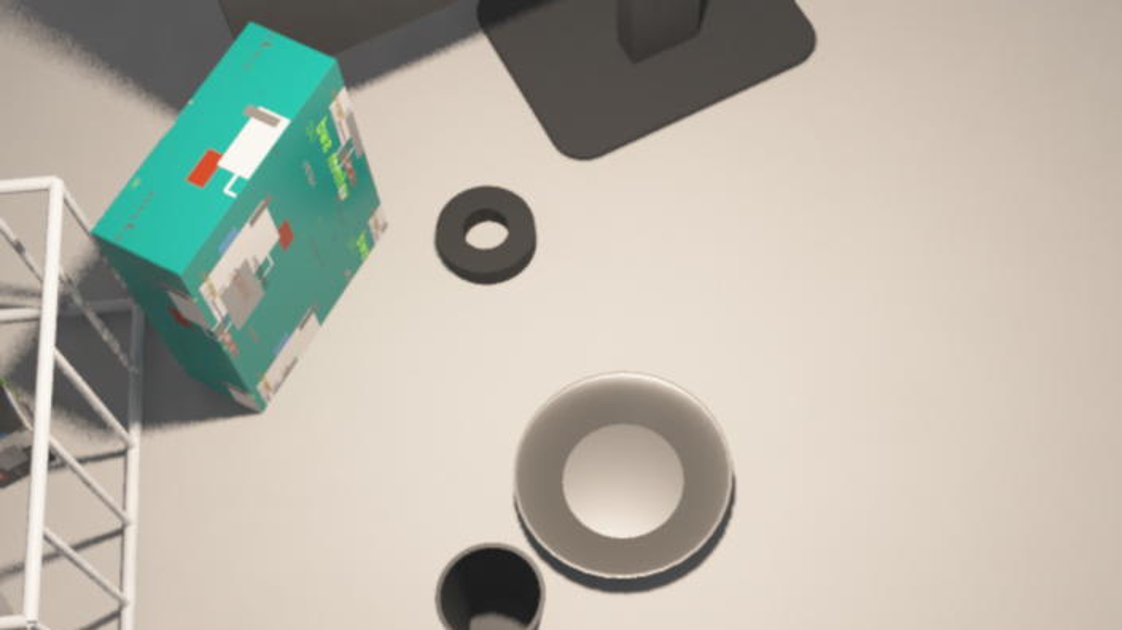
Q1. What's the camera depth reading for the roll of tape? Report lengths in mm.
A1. roughly 1041 mm

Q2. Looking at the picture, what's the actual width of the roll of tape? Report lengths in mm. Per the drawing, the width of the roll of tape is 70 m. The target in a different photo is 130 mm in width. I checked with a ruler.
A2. Roughly 70 mm. The 70 m figure must have the wrong number or unit.

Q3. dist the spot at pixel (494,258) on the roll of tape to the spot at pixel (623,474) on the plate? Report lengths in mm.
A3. roughly 179 mm

